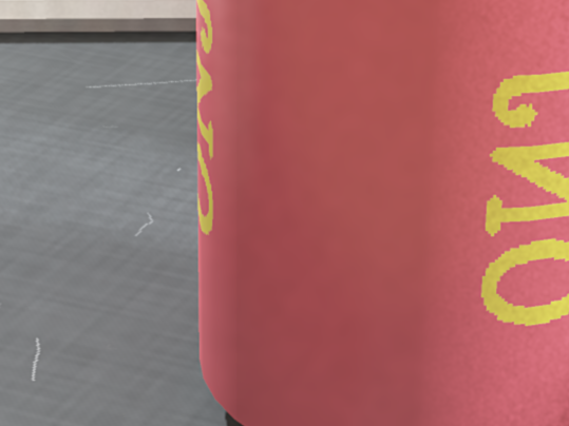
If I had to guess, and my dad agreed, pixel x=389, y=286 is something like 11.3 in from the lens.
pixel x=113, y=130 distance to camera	13.7 in.
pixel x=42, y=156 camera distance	13.3 in.
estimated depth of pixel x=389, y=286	9 in.
